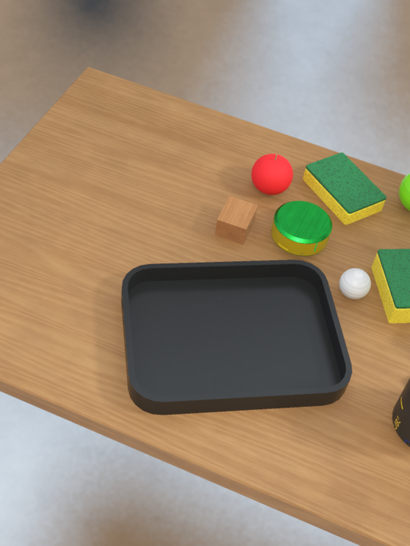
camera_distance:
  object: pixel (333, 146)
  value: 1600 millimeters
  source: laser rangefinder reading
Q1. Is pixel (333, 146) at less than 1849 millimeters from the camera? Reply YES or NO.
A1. YES

